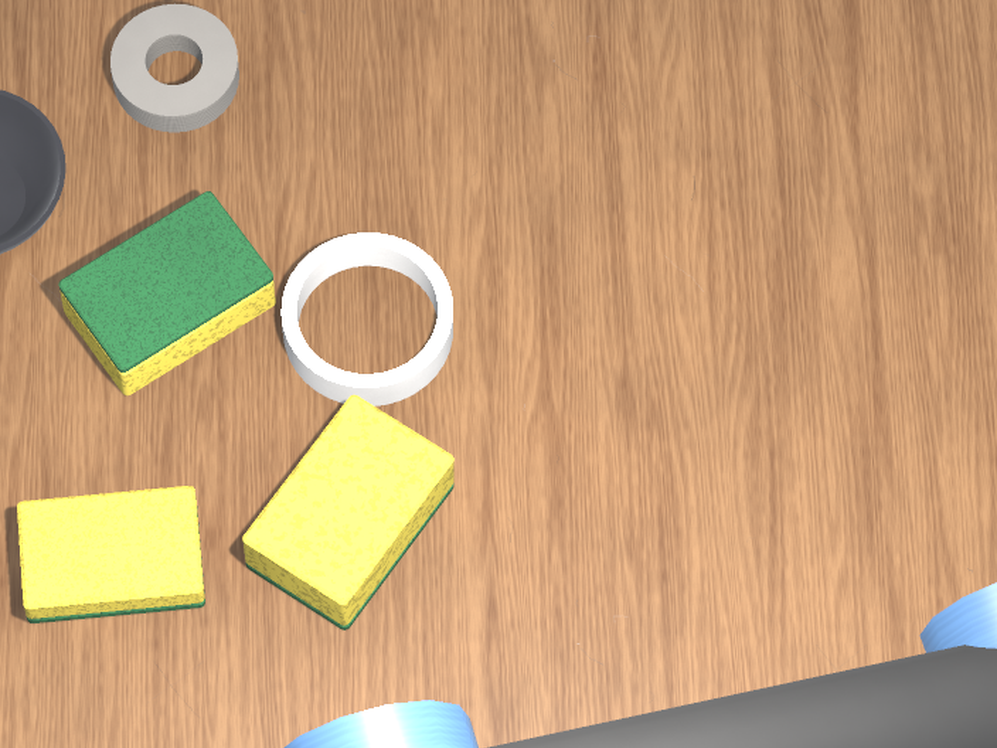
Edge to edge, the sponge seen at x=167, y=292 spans 7 cm.
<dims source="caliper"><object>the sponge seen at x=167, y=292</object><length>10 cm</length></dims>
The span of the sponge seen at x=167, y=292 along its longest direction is 10 cm.
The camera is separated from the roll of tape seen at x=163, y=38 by 230 cm.
